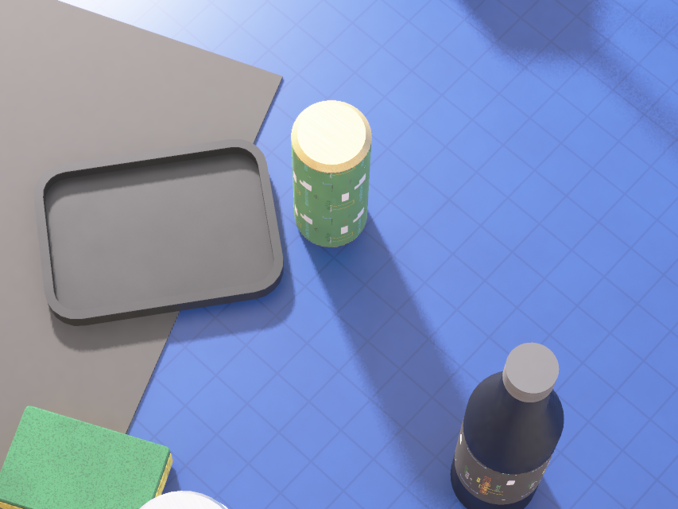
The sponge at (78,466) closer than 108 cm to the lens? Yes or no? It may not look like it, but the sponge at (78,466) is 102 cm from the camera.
Yes.
